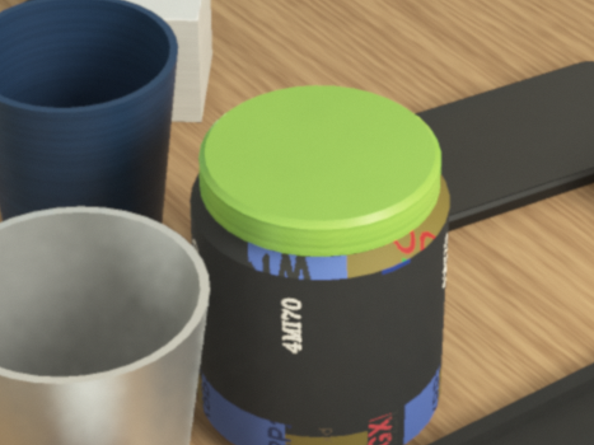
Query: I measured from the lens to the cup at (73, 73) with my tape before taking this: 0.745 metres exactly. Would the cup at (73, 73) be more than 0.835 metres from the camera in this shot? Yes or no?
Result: no
